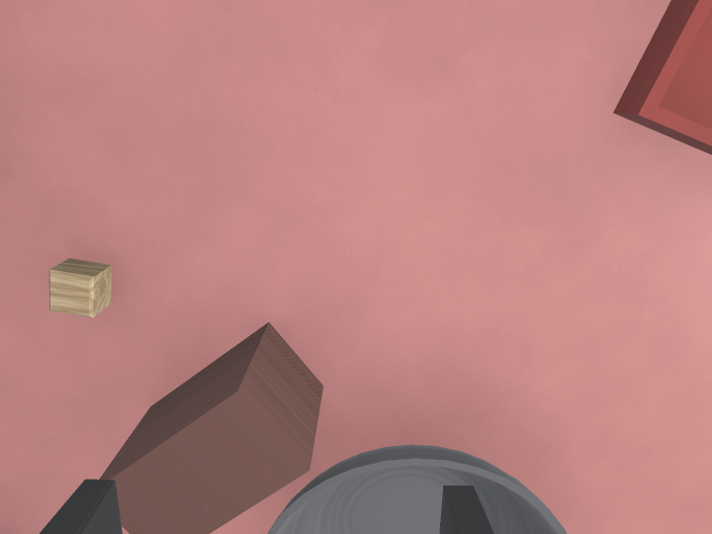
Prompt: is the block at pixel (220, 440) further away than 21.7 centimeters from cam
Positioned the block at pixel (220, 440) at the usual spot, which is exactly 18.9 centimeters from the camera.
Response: No.

